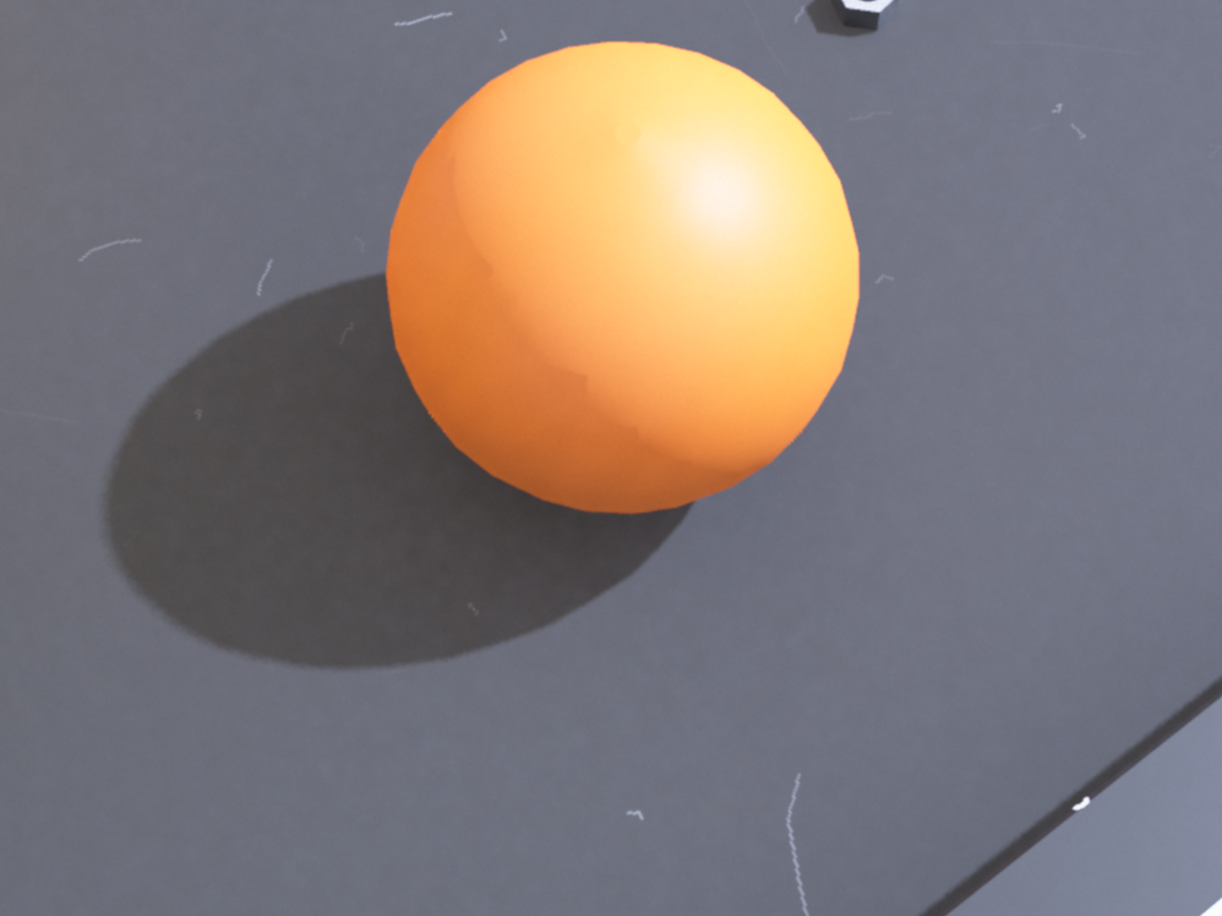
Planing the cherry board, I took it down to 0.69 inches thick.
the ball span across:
2.6 inches
